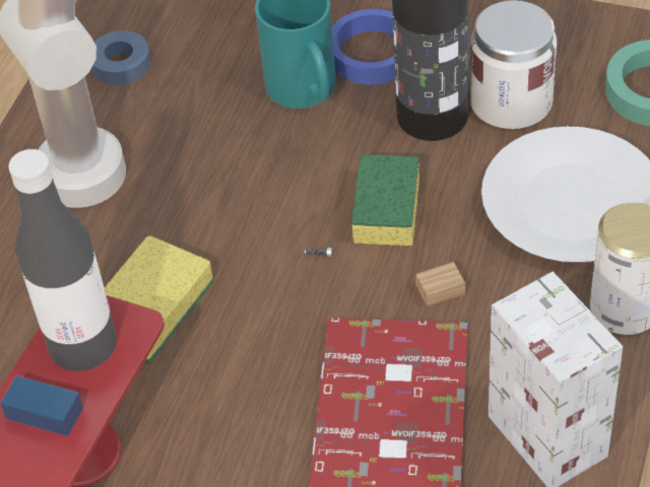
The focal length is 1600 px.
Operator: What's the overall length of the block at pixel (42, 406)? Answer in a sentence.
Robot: It's about 0.06 metres long.
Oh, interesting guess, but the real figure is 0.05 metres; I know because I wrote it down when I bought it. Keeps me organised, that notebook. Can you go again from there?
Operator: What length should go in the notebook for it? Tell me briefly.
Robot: 0.05 metres end to end.
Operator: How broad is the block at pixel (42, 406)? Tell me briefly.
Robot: 0.03 metres wide.
